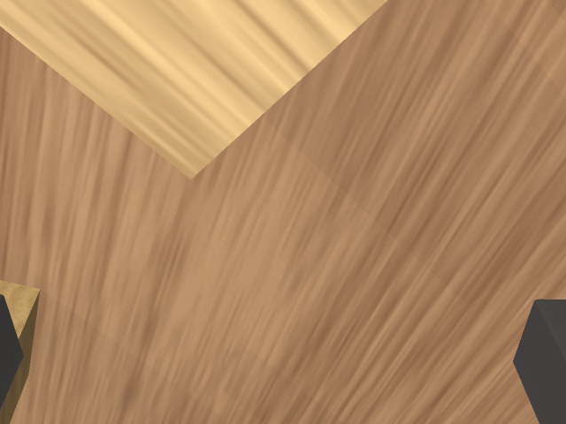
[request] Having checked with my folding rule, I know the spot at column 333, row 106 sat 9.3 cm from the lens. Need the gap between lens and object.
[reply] 9.3 cm
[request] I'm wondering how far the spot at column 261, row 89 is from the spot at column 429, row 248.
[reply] 6.2 cm
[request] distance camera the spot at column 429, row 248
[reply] 10.9 cm
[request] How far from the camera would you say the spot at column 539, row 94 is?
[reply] 9.3 cm
